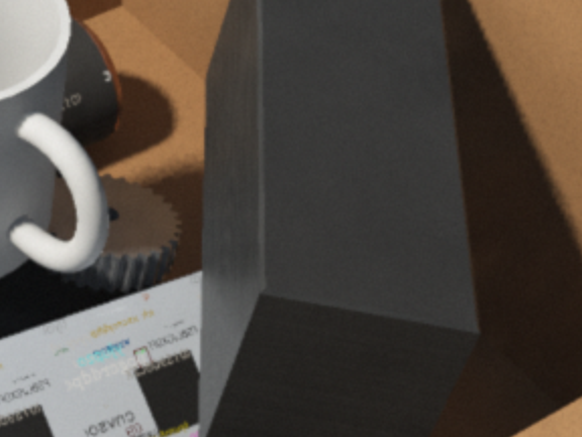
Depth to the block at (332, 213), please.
~22.2 inches.
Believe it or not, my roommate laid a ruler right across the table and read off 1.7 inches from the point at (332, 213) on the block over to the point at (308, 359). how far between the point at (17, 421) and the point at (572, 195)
~8.5 inches.
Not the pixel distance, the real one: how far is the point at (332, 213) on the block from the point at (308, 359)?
1.7 inches.
